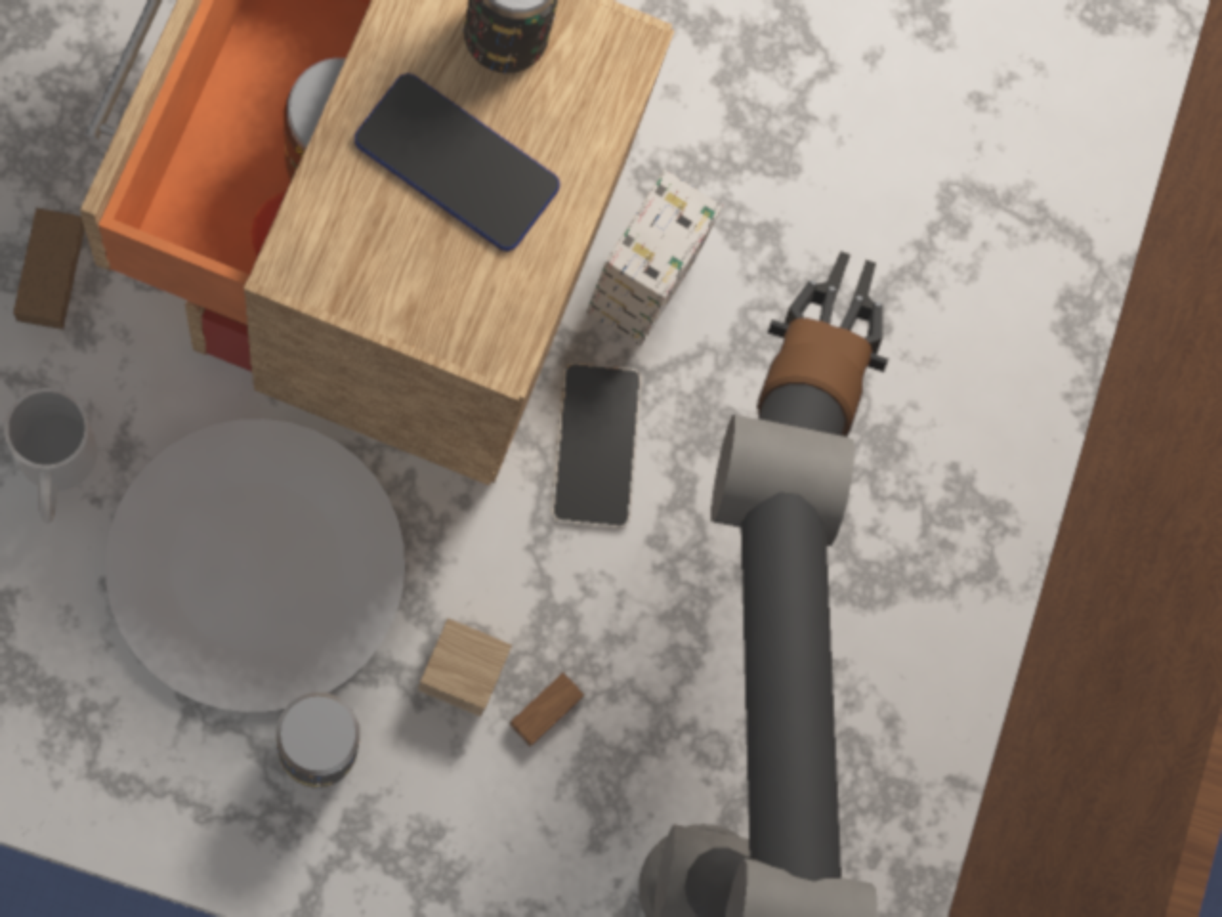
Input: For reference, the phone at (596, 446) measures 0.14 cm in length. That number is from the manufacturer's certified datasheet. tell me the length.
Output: I think there's been a mix-up: it looks like 0.14 metres, not 0.14 cm.
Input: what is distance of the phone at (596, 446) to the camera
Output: 2.25 metres
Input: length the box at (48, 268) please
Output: 0.1 metres
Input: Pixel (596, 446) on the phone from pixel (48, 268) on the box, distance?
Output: 0.49 metres
